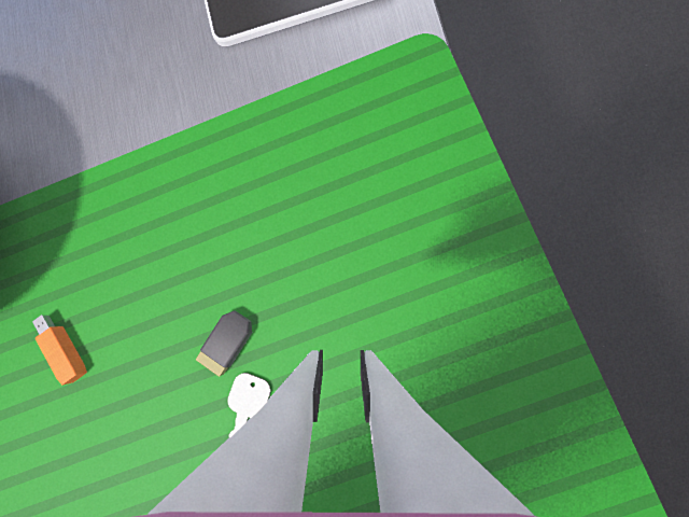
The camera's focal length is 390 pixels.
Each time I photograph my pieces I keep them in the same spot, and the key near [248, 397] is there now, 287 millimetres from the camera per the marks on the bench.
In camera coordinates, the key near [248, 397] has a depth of 287 millimetres.
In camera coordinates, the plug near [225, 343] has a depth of 286 millimetres.
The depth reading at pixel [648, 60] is 1044 millimetres.
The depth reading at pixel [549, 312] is 278 millimetres.
